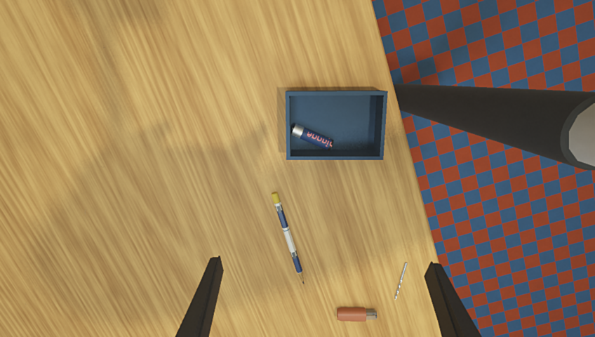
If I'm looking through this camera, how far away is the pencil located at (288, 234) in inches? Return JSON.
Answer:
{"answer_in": 16.7}
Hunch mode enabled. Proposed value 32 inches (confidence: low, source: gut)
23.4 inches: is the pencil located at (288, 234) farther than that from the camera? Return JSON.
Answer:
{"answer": false}
